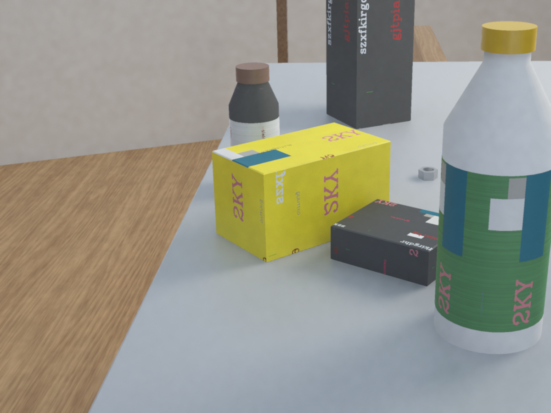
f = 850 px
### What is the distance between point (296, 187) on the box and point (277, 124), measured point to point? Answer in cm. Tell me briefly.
About 14.2 centimeters apart.

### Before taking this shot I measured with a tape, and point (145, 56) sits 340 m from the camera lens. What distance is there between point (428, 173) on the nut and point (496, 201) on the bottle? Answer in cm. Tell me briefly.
Close to 32.1 centimeters.

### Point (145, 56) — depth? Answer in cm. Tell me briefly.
Roughly 339.3 centimeters. The 340 m figure must have the wrong number or unit.

